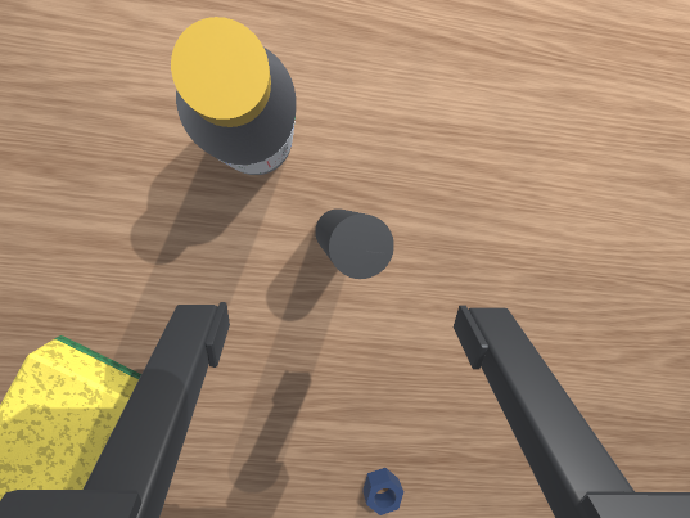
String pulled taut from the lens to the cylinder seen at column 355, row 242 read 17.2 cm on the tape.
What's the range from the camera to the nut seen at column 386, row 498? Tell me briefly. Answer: 28.7 cm.
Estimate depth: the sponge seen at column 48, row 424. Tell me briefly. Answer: 21 cm.
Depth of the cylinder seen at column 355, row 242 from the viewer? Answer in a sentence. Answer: That's 17.2 cm.
